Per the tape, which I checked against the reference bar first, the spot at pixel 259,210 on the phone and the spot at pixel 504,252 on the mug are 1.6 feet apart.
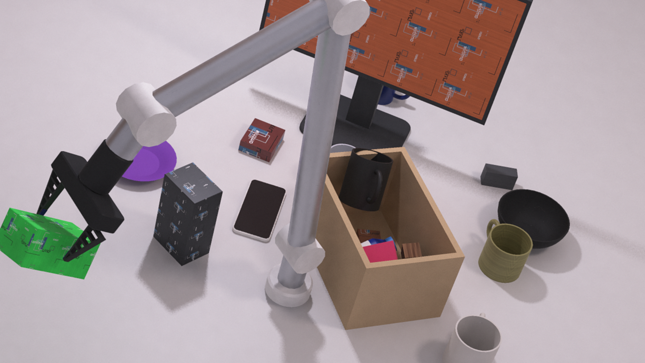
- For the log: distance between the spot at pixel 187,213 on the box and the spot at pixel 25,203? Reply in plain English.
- The distance from the spot at pixel 187,213 on the box to the spot at pixel 25,203 is 1.1 feet.
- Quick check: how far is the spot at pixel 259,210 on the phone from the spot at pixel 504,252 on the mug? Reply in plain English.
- As the crow flies, the spot at pixel 259,210 on the phone to the spot at pixel 504,252 on the mug is 1.6 feet.
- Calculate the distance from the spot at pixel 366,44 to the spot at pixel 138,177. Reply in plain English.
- A string stretched from the spot at pixel 366,44 to the spot at pixel 138,177 would measure 1.8 feet.
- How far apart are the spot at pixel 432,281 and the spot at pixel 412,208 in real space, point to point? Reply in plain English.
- The 3D distance between the spot at pixel 432,281 and the spot at pixel 412,208 comes to 0.6 feet.
